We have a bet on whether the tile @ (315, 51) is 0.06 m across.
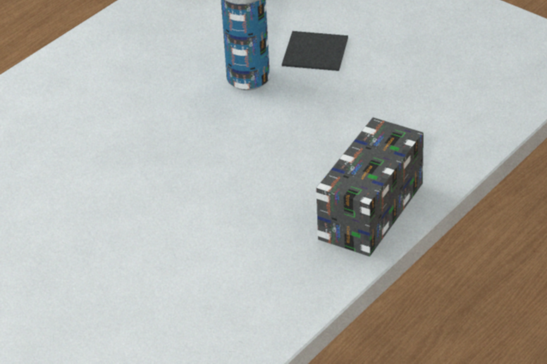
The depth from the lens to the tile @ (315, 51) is 2.06 m.
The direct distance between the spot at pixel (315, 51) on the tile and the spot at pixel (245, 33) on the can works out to 0.14 m.
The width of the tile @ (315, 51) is 0.07 m.
